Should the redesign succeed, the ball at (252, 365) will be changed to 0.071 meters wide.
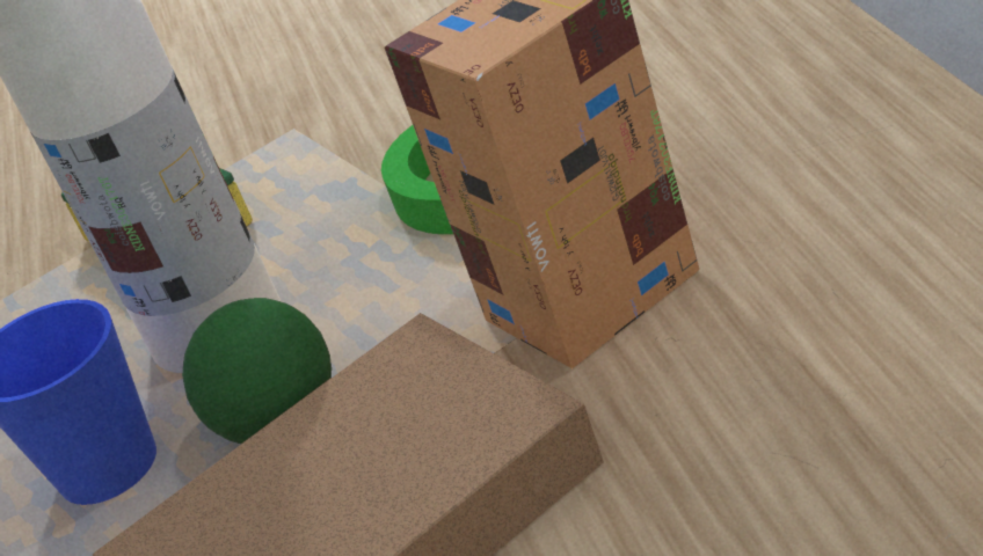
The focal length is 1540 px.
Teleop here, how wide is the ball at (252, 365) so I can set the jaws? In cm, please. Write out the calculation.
Distance from the camera ≈ 72.0 cm
Opposite edges: (190, 405), (308, 318)
Span in the image = √((308 − 190)² + (405 − 318)²) = 147 px
True span = distance from the camera × span in the image / focal length = 72.0 × 147 / 1540 = 6.9 cm
